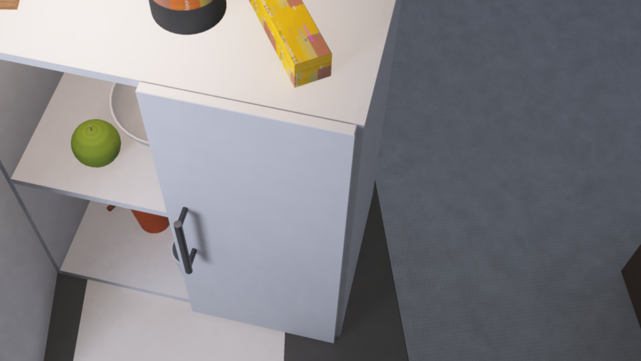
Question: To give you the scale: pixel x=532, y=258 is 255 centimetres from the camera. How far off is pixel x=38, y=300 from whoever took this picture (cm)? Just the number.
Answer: 135

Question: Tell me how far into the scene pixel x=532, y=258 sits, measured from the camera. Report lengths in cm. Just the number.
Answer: 255

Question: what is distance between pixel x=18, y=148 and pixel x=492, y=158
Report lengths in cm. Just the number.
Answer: 182

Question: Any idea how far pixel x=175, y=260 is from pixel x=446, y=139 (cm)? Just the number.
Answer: 157

